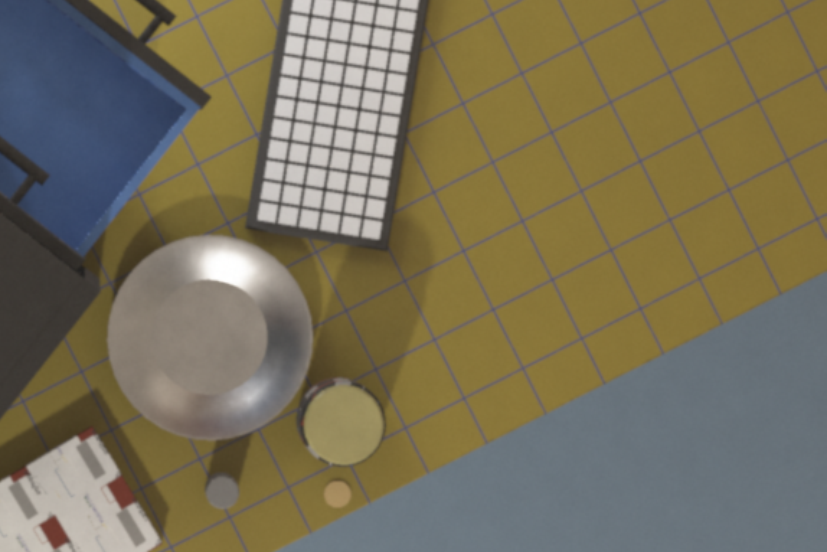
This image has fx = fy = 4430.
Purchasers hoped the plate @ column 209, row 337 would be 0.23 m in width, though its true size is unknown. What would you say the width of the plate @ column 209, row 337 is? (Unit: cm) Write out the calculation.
Distance from the camera ≈ 398.8 cm
Edges: (108, 337), (311, 337)
Apparent span = 311 - 108 = 203 px
Real span = distance from the camera · apparent span / focal length = 398.8 · 203 / 4430 = 18.3 cm
